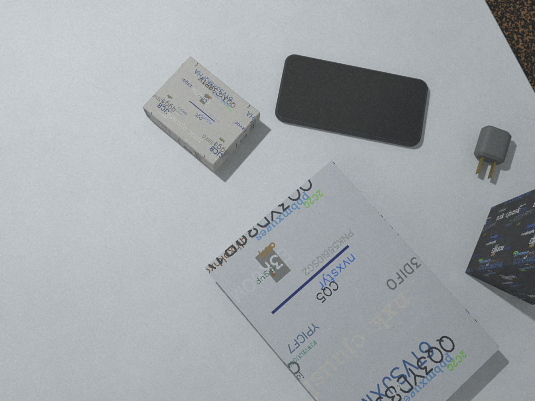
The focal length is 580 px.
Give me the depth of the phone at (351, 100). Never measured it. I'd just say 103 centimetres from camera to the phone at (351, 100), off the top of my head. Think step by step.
True span ≈ 7.2 cm
Opposite edges: (346, 134), (359, 67)
Apparent span = √((359 − 346)² + (134 − 67)²) = 68 px
Distance = focal length × true span ÷ apparent span = 580 × 7.2 ÷ 68 = 61.4 cm
